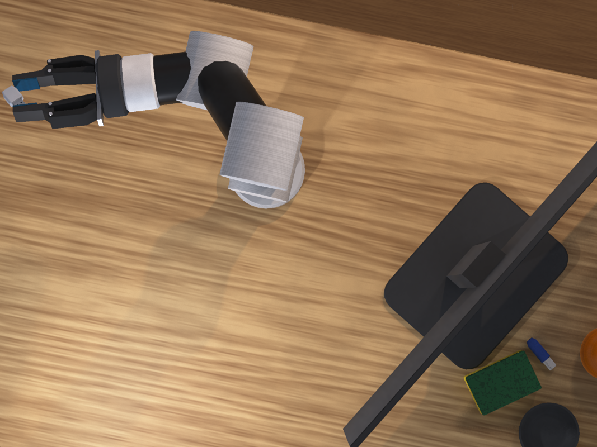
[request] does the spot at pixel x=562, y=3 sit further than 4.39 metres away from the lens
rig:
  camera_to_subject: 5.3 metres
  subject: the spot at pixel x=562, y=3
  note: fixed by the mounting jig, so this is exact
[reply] yes
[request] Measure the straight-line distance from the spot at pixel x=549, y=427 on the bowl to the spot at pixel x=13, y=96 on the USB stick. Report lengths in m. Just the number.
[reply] 1.18
